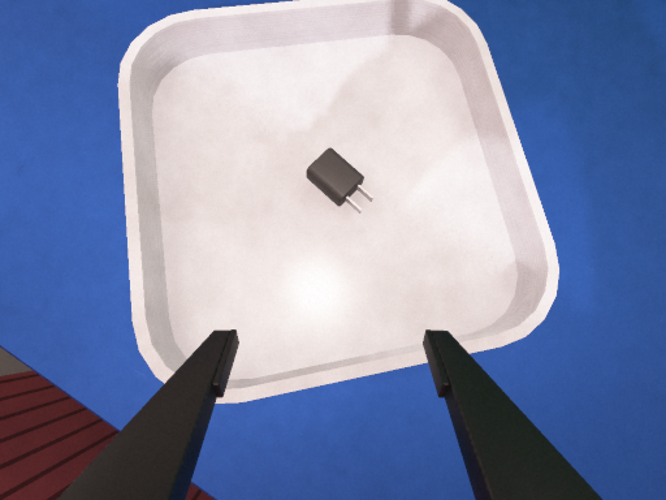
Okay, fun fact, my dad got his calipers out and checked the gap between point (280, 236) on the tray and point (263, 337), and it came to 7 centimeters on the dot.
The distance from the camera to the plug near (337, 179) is 22 centimeters.
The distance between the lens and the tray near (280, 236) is 23 centimeters.
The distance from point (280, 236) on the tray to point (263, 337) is 7 centimeters.
